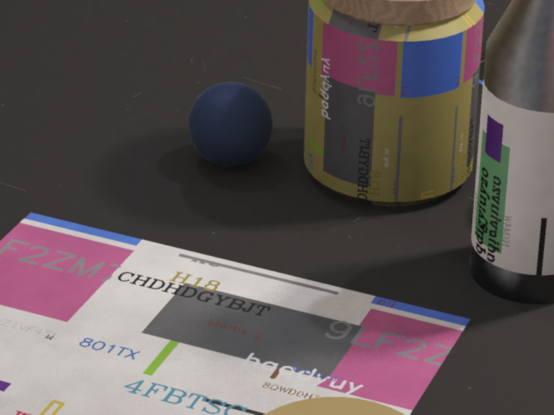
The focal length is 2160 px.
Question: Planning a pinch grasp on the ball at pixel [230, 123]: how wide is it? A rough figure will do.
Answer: Roughly 4 cm

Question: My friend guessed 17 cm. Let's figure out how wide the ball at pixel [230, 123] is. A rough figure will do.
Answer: Roughly 4 cm

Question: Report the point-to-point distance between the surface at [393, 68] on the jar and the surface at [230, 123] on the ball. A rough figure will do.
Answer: Roughly 9 cm

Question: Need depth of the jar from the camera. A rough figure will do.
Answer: Roughly 96 cm

